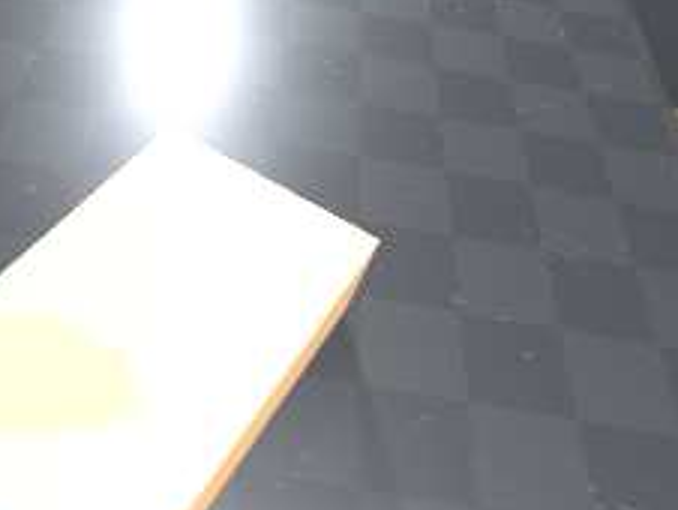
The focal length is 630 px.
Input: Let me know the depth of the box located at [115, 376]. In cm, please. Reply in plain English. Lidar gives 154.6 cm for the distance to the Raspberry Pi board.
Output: Around 22.7 cm.
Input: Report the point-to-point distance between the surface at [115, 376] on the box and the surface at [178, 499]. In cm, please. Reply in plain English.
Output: Around 5.4 cm.
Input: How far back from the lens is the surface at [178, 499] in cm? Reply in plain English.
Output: Estimated at 20.4 cm.
